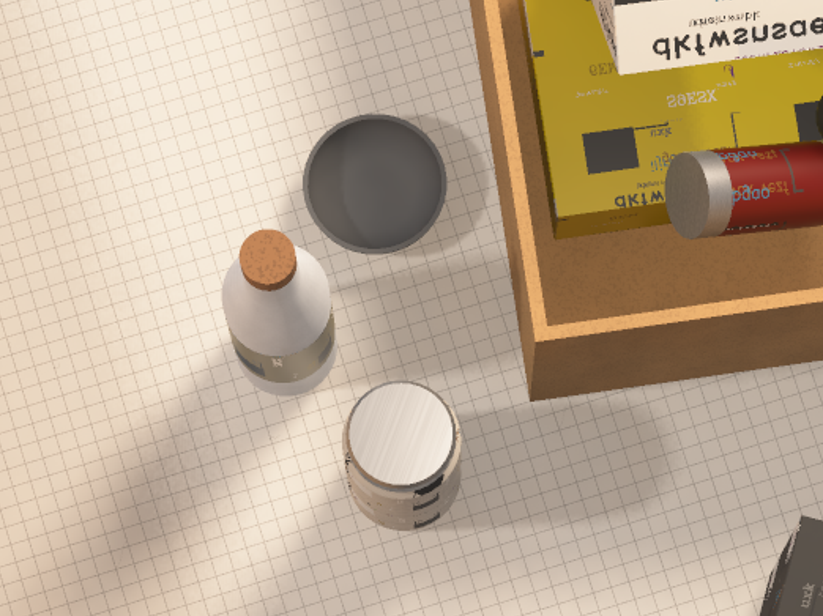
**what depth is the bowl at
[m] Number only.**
2.29

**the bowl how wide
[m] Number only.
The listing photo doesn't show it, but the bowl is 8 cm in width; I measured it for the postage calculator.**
0.08

